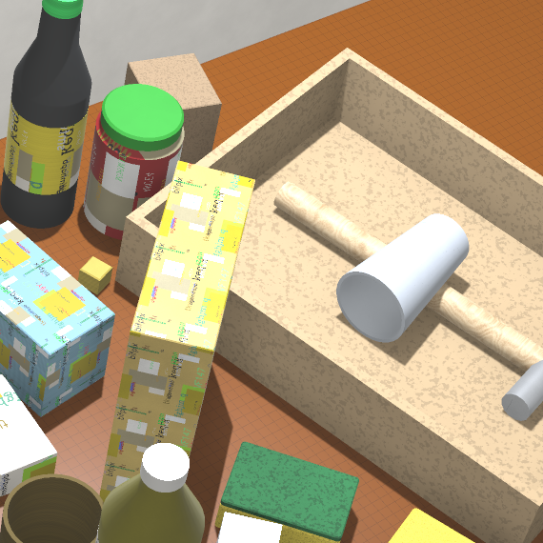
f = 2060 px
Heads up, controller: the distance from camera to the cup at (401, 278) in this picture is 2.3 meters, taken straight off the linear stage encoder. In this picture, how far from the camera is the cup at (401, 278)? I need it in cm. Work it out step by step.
Depth = 230.0 cm (given)
No estimate is needed, so the answer is 230.0 cm.
